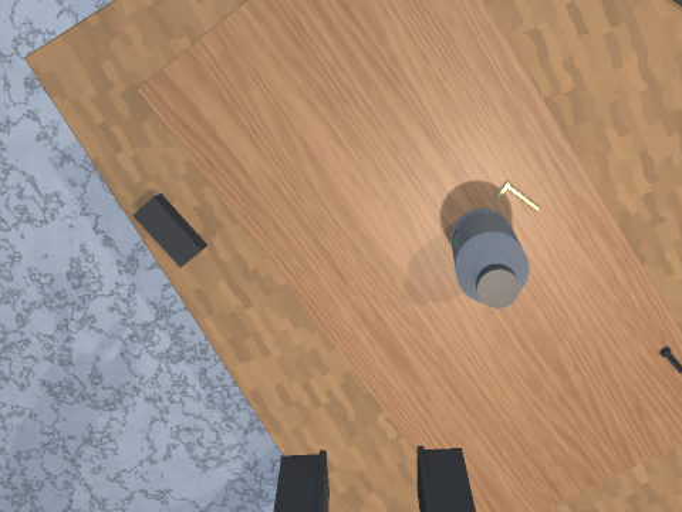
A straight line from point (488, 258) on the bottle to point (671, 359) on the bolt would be 249 mm long.
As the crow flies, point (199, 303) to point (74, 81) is 232 mm.
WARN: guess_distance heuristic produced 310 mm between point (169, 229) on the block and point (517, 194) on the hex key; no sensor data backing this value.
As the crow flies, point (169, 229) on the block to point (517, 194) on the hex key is 318 mm.
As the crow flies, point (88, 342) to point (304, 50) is 1216 mm.
